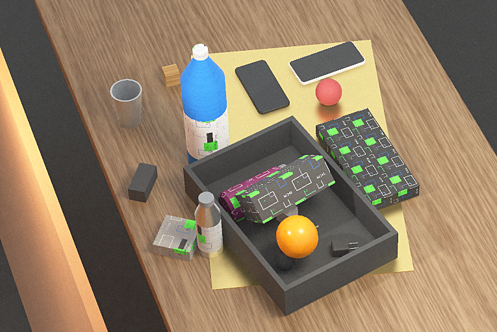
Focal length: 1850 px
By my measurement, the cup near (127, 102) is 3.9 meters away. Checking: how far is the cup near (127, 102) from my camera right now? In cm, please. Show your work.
Distance from the camera ≈ 390.0 cm (given)
So the depth is 390.0 cm.
